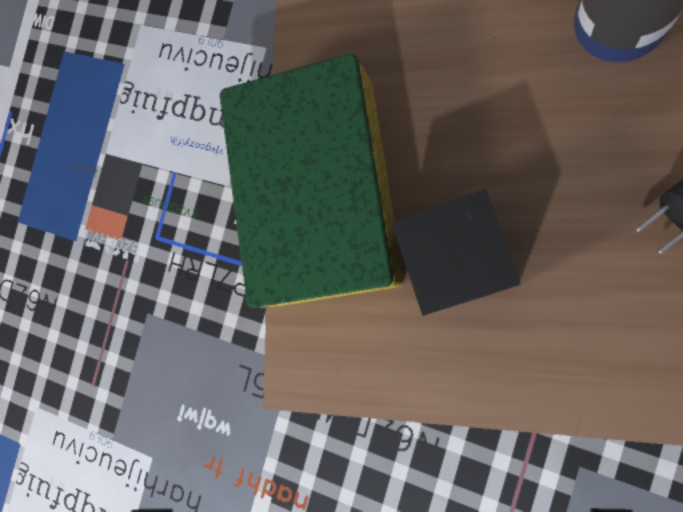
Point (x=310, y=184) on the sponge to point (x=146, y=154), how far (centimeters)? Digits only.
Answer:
12.5
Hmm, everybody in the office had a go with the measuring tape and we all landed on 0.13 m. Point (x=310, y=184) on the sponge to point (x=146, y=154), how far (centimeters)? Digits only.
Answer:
13
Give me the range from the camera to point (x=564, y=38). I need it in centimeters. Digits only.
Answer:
28.4
